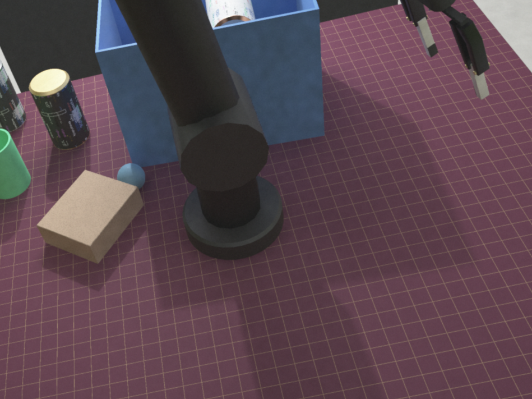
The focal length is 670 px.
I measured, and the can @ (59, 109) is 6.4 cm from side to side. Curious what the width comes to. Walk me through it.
Actual span = 6.4 cm (given)
There's nothing to calculate: the width is 6.4 cm.
